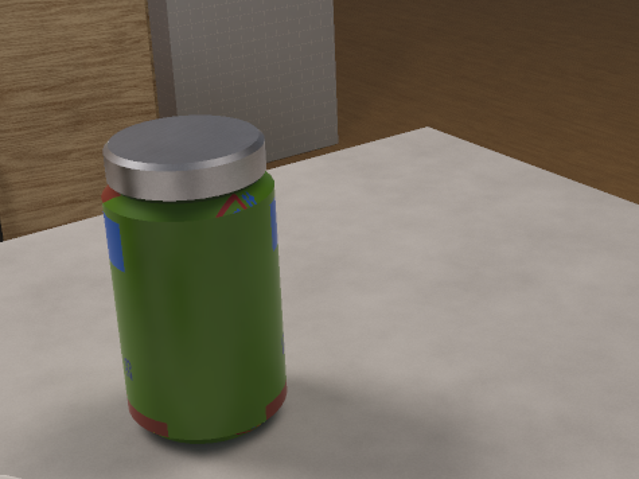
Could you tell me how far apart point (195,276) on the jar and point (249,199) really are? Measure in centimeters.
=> 3.4 cm
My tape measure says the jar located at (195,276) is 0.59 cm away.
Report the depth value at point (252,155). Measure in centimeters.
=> 39.3 cm
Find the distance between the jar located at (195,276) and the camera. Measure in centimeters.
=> Roughly 39.3 cm. The 0.59 cm figure must have the wrong number or unit.
